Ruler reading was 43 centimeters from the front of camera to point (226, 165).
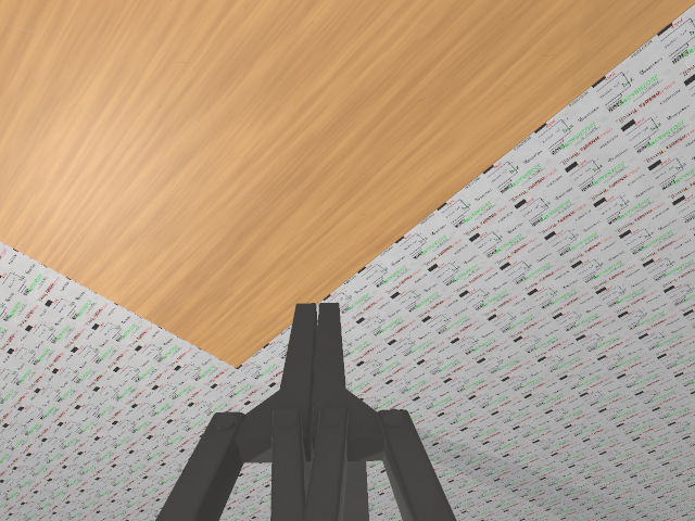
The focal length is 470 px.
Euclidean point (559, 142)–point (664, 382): 106 centimeters
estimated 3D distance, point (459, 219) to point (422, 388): 68 centimeters
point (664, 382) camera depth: 159 centimeters
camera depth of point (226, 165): 43 centimeters
